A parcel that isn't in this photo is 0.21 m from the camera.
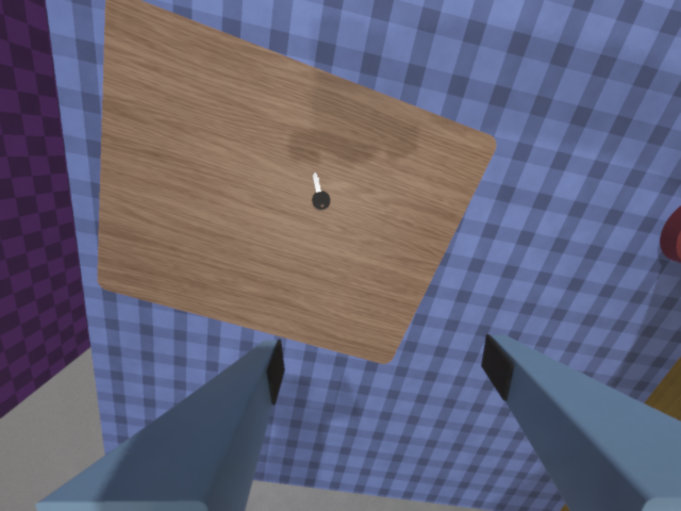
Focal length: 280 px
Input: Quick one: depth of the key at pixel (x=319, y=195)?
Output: approx. 0.321 m
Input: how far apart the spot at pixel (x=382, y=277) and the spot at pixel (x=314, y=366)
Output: approx. 0.172 m
